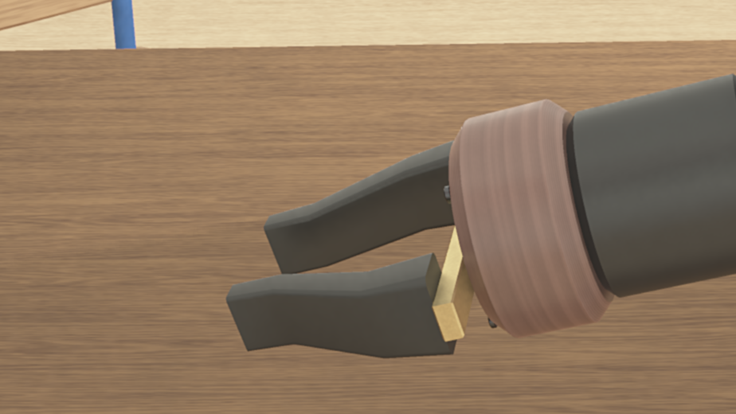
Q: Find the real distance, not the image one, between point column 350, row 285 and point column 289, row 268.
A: roughly 72 mm
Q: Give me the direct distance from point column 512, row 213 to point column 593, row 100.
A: roughly 764 mm
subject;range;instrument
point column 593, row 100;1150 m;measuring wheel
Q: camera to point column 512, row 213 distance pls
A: roughly 403 mm
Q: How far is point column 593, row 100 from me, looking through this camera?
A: About 1150 mm, going by the photo. Is 1150 m a typo?
